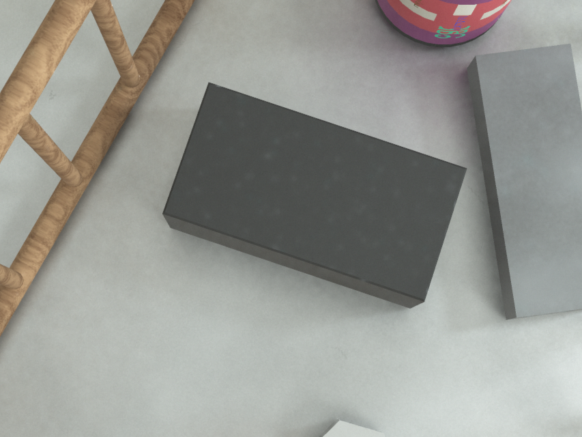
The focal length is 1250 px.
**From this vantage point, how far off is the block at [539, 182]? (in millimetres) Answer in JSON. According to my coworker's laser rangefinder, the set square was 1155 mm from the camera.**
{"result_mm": 509}

